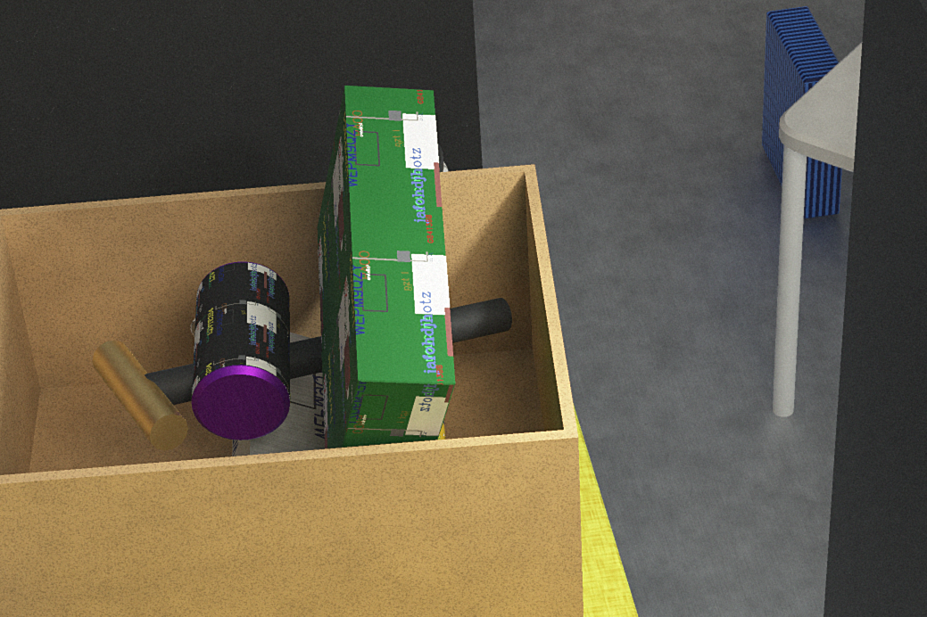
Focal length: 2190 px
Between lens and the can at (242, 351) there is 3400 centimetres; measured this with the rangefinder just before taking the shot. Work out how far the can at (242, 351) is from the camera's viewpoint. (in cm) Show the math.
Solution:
3400 centimetres can't be right, so I'll go by the picture.
Physical size ≈ 6.5 cm
Edge pixels: (194, 350), (289, 350)
Size in pixels = 289 − 194 = 95 px
Distance = focal length × physical size ÷ size in pixels = 2190 × 6.5 ÷ 95 = 149.8 cm
